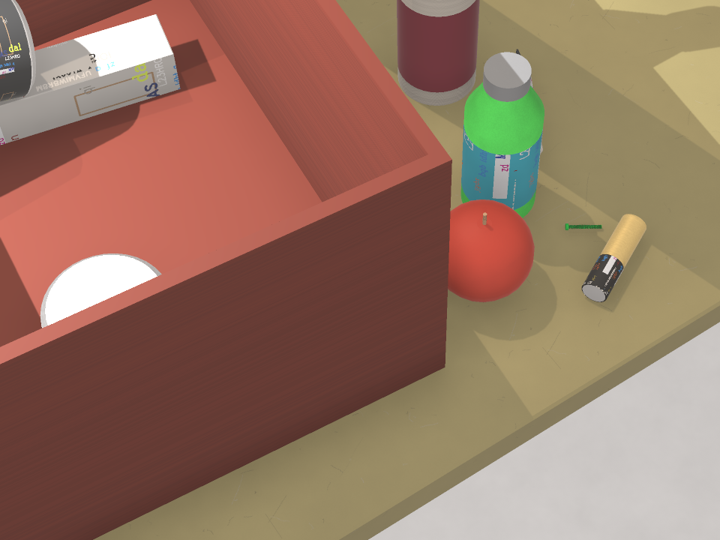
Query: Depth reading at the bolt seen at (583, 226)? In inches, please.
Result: The depth is 41.3 inches.
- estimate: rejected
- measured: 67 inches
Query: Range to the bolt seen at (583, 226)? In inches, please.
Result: The depth is 67 inches.
